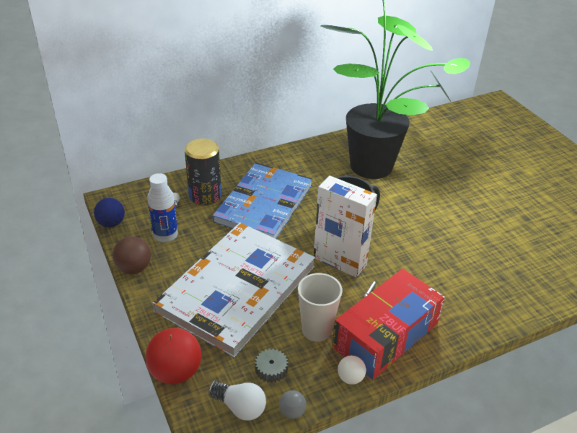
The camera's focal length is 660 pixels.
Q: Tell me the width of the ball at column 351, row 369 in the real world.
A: 0.041 m
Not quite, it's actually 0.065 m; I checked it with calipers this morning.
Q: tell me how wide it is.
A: 0.065 m
